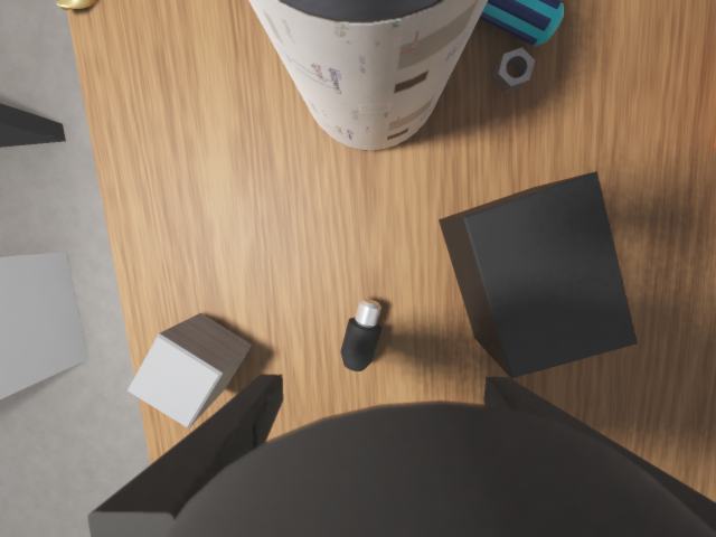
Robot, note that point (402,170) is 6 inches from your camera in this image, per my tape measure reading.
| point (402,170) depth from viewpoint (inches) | 6 |
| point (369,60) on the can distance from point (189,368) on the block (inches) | 6 |
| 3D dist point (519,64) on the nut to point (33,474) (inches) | 79 |
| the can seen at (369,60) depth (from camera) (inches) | 3 |
